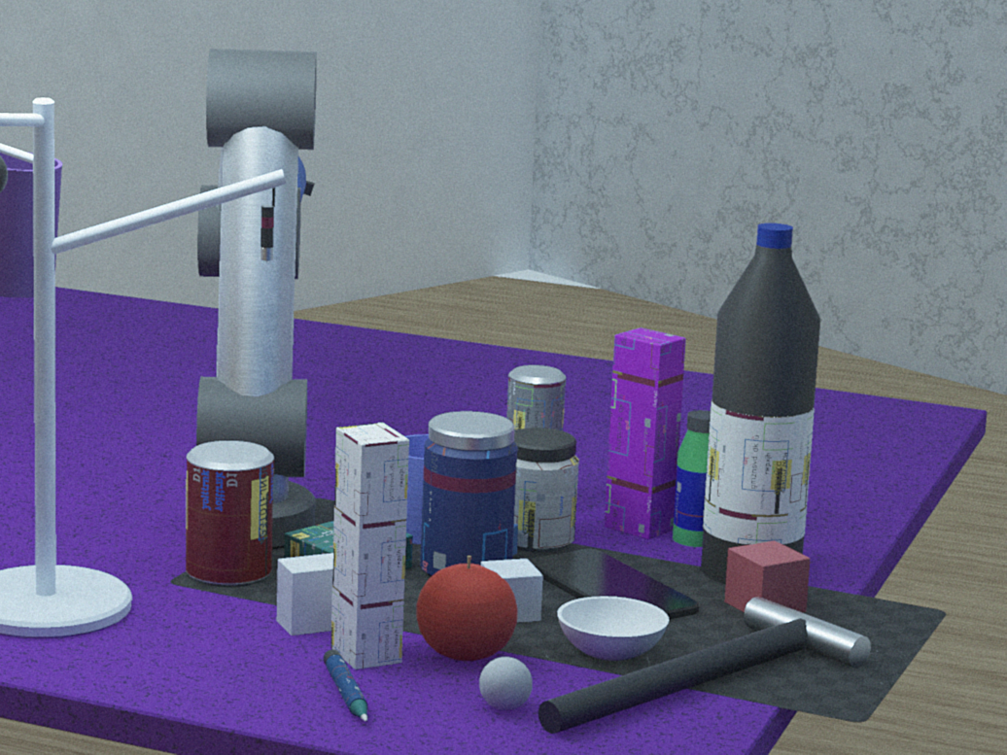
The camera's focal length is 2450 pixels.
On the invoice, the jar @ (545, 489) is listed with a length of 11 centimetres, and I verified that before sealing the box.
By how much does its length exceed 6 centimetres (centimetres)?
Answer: 5 centimetres
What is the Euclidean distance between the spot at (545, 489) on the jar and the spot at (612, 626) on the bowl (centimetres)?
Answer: 21 centimetres
